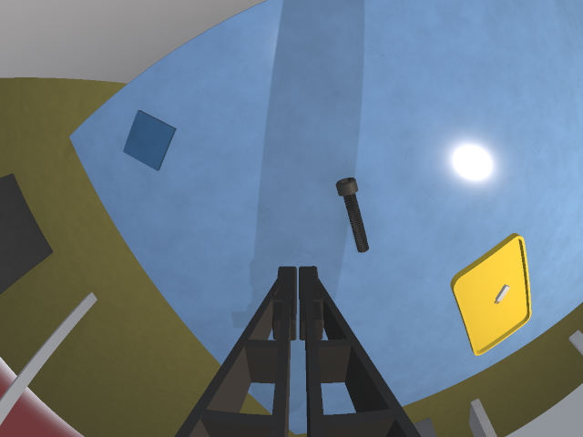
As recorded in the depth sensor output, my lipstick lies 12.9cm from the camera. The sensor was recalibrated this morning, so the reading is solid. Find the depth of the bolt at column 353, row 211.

~41.2cm

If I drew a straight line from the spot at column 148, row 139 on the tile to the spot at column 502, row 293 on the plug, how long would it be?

~76.1cm

